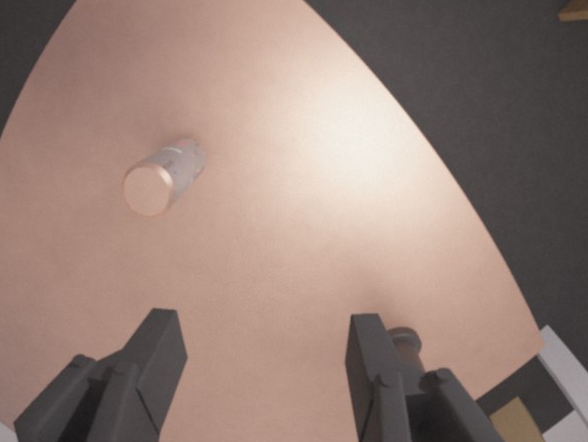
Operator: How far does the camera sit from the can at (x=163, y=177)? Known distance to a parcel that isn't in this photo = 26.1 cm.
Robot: ~26.3 cm
